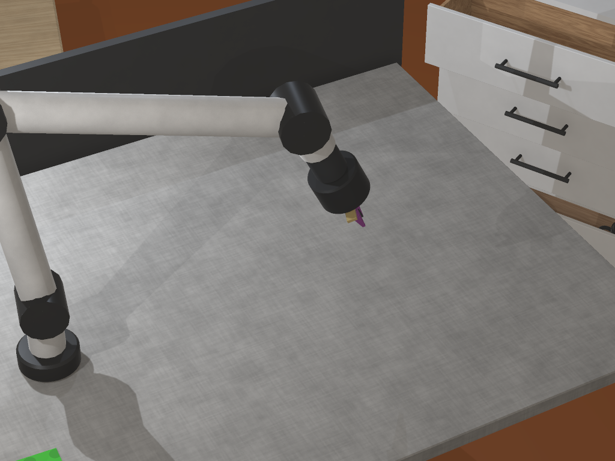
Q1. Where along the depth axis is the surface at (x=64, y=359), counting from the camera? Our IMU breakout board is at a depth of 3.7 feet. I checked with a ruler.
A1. 8.1 feet

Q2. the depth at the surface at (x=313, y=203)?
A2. 9.3 feet

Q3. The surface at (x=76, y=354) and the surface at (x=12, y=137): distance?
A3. 1.7 feet

